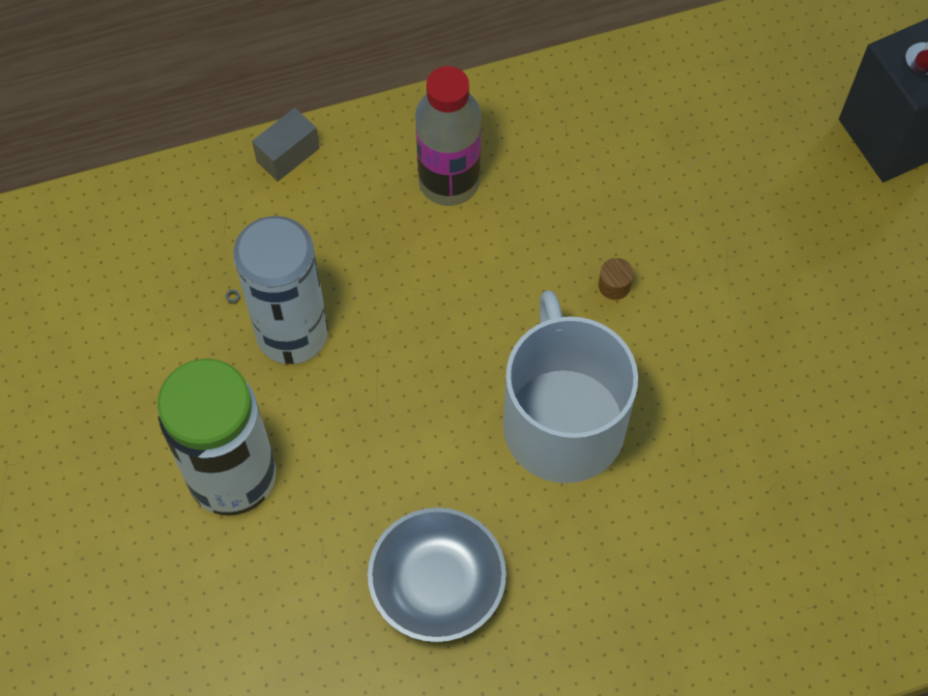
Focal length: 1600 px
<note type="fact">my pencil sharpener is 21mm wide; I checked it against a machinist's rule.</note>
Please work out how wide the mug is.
91mm
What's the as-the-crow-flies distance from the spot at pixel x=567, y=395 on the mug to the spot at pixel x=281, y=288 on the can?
231mm
